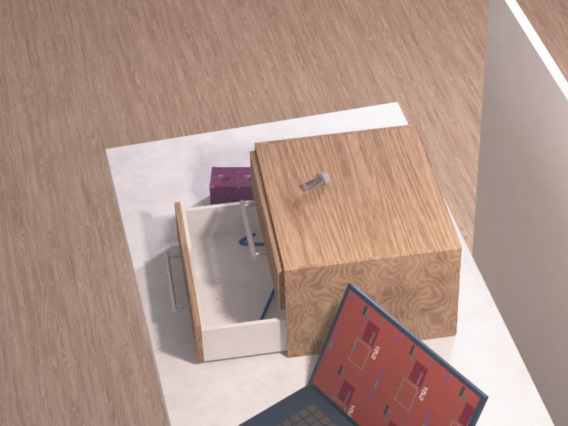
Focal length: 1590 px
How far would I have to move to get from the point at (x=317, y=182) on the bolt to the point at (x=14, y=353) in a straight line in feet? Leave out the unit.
5
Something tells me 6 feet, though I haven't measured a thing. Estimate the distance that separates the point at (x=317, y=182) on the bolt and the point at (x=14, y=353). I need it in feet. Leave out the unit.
5
